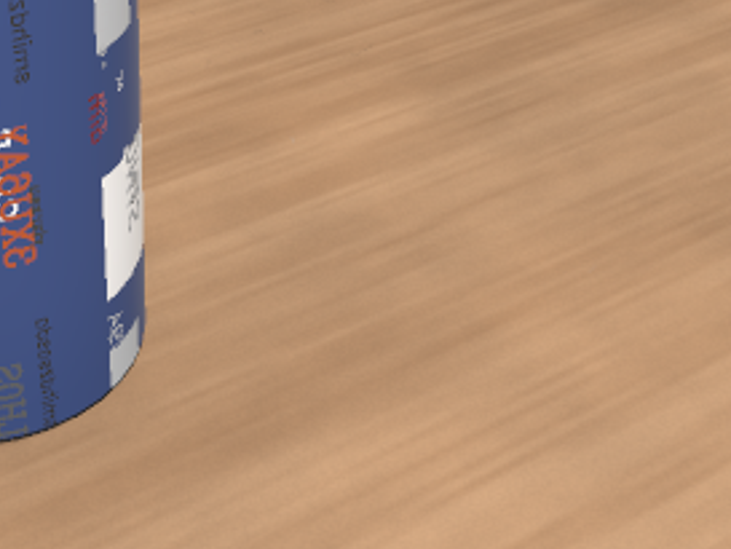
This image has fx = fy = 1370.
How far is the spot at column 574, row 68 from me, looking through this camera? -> I'd estimate 37.2 cm.
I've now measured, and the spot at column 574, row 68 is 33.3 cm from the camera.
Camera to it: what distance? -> It's 33.3 cm, as stated.
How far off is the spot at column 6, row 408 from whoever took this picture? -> It's 21.3 cm away.
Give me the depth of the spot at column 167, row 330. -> 24.8 cm.
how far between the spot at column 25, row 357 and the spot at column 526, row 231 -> Straight line: 11.2 cm.
